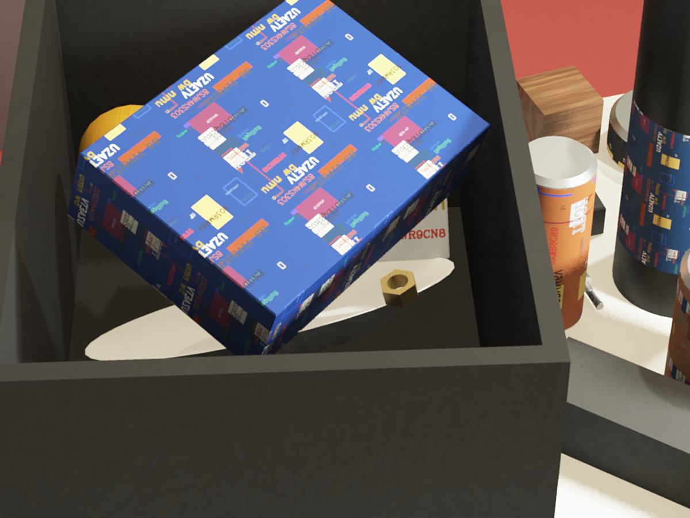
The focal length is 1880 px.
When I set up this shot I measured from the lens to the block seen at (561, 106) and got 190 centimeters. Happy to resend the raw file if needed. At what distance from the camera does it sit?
190 centimeters
